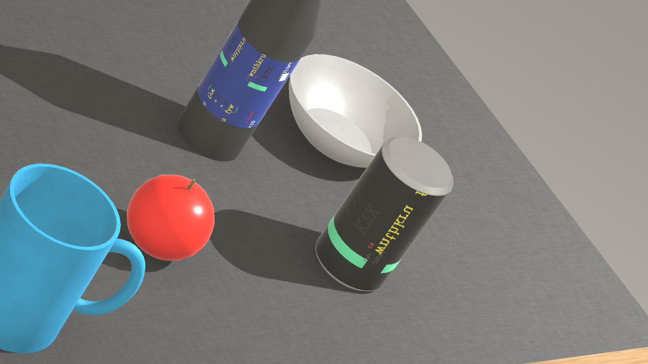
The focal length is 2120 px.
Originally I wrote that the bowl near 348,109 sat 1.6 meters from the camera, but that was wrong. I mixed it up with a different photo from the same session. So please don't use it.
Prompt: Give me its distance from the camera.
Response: Approximately 1.9 meters

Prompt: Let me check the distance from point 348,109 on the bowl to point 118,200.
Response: Approximately 0.3 meters

